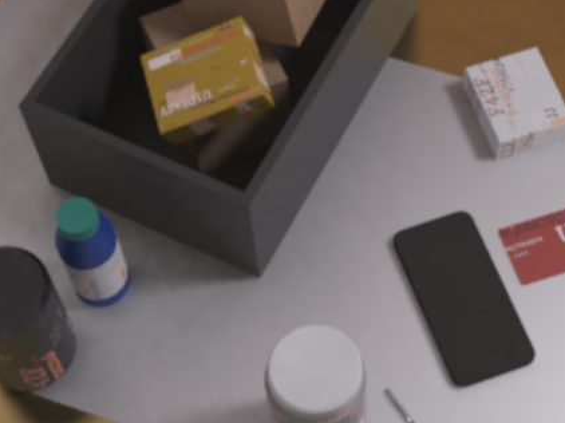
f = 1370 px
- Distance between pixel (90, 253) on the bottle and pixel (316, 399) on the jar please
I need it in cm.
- Around 22.2cm.
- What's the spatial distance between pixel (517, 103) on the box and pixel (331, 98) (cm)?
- Around 16.5cm.
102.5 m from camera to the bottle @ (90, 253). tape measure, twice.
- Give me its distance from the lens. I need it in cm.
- 102.5 m can't be right. It looks like about 102.5cm.
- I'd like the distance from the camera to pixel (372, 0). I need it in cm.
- Around 108.2cm.
